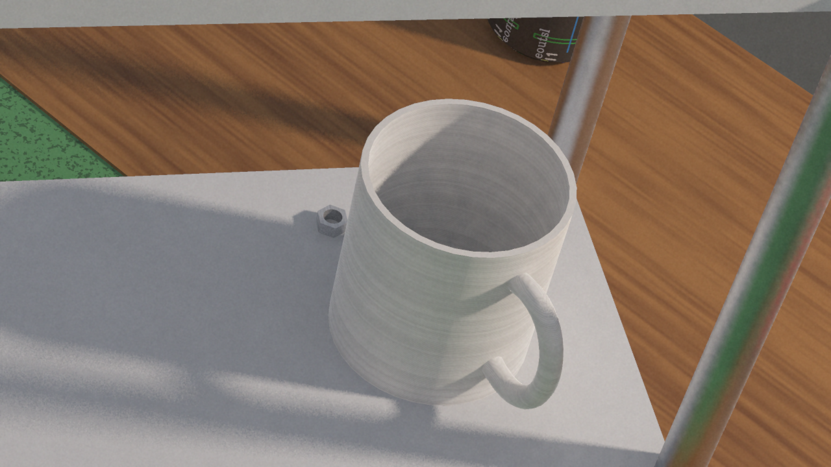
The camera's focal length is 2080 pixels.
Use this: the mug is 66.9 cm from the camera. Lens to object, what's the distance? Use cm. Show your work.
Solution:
Depth ~ 66.9 cm, as given
So the depth is 66.9 cm.
